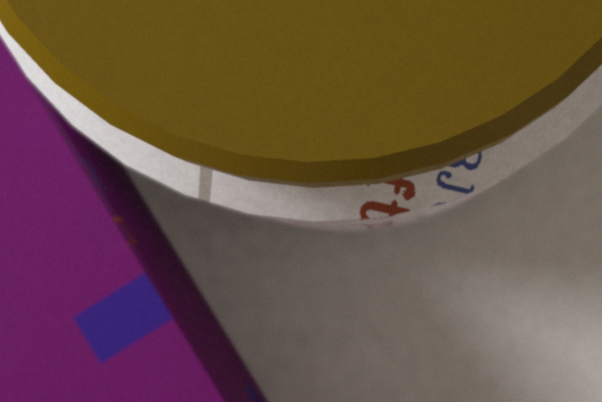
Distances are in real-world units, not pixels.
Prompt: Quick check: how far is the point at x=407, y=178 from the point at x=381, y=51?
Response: About 21 millimetres.

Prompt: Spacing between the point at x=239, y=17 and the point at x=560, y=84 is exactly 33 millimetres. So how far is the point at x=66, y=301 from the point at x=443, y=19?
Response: Straight line: 108 millimetres.

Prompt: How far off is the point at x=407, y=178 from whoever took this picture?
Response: The camera is 151 millimetres from the point at x=407, y=178.

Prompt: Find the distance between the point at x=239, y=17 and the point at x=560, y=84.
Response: It comes to 33 millimetres.

